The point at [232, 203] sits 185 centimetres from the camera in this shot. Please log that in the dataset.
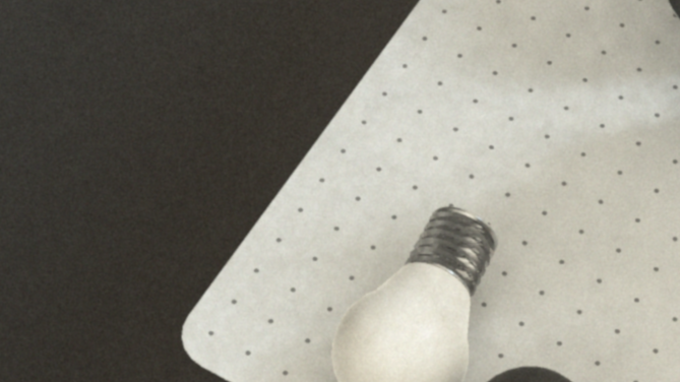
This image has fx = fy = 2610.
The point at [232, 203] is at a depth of 185 centimetres.
